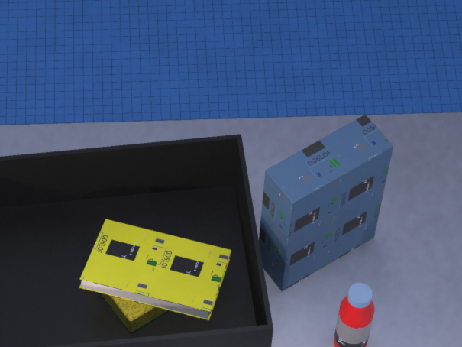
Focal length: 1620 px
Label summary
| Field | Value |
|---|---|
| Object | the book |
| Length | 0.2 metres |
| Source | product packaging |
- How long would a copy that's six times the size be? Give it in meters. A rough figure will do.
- 1.2 metres.
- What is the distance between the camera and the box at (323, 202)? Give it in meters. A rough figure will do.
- 2.3 metres.
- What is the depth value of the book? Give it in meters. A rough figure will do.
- 2.4 metres.
